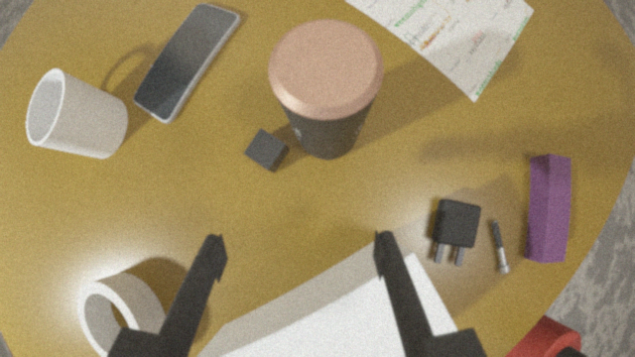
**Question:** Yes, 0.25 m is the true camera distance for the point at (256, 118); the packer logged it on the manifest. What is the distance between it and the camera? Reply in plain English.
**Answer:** It's 0.25 m away.

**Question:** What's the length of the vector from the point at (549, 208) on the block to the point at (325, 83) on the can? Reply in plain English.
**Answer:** 0.246 m

